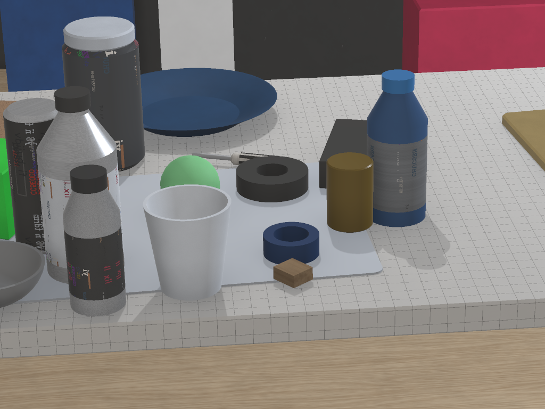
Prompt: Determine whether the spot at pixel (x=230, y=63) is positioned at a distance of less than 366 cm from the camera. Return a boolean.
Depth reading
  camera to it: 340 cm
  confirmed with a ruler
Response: true

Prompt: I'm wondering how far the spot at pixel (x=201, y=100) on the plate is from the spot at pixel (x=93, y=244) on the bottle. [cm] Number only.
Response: 43

